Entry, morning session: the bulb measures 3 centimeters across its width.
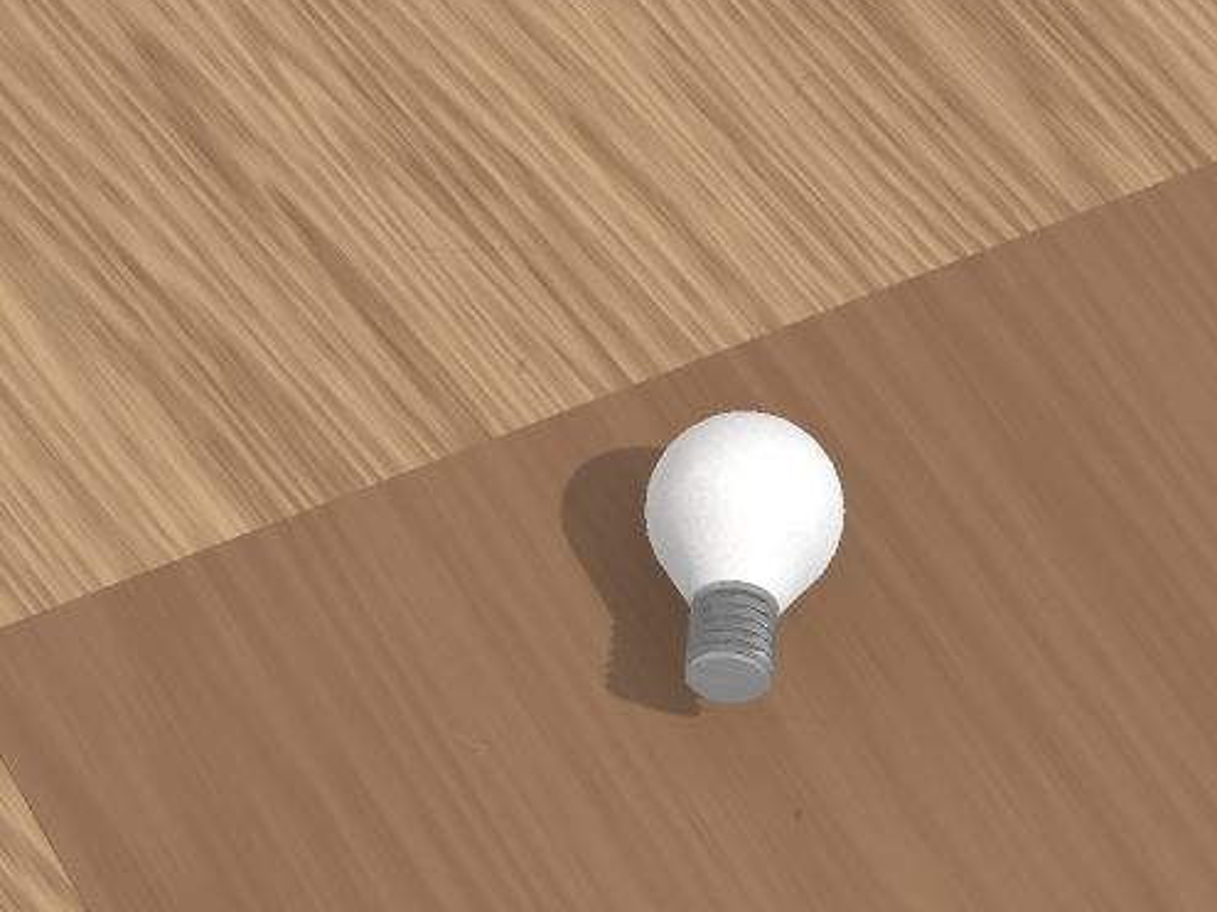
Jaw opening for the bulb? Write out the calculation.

Real size = 3.0 cm, as given
There's nothing to calculate: the width is 3.0 cm.
